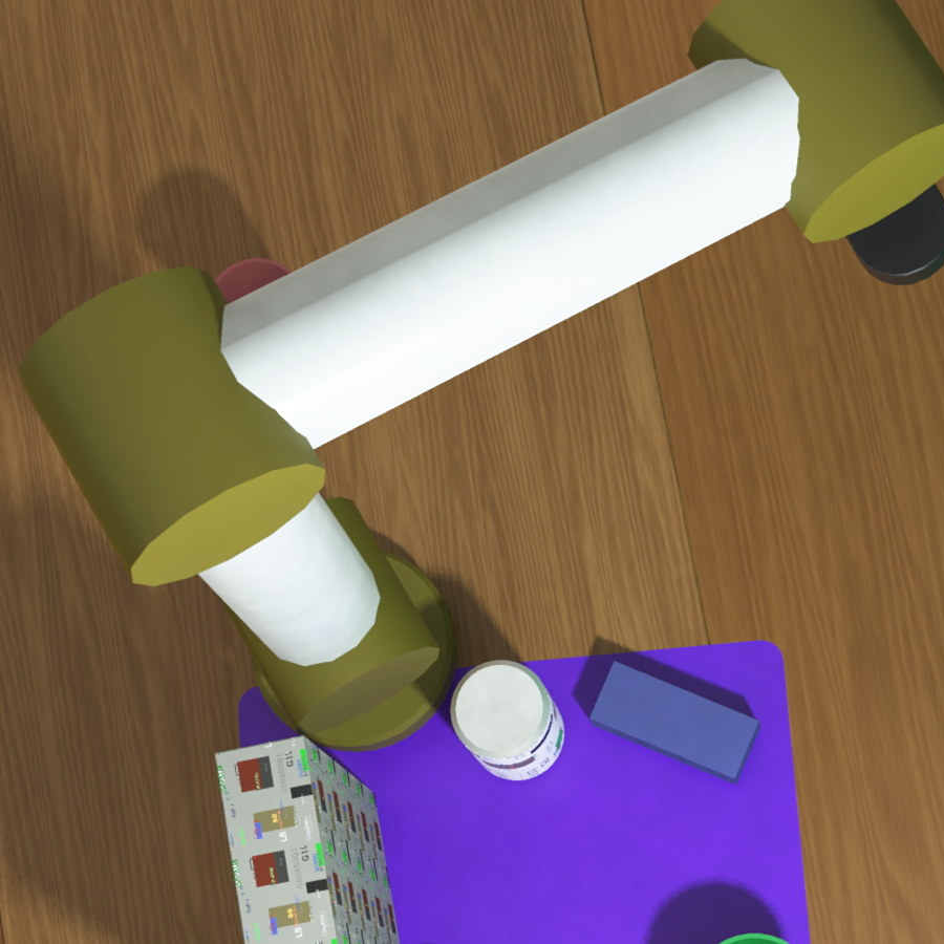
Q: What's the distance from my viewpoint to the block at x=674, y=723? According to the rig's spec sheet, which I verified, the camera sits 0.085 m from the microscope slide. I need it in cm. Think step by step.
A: Real span ~ 4.6 cm
Endpoints: (662, 753), (687, 691)
Span in pixels = sqrt((687 - 662)**2 + (753 - 691)**2) = 67 px
Focal length ~ 2880 px
Depth = focal length * real span / span in pixels = 2880 * 4.6 / 67 = 197.7 cm
